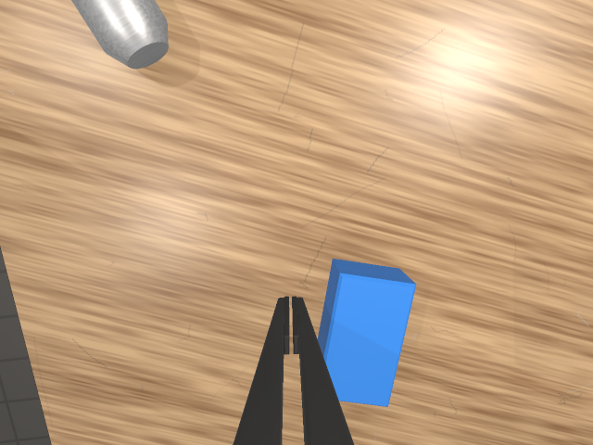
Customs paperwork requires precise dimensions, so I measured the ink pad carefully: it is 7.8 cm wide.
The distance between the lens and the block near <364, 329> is 12.6 cm.
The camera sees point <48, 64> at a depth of 12.6 cm.
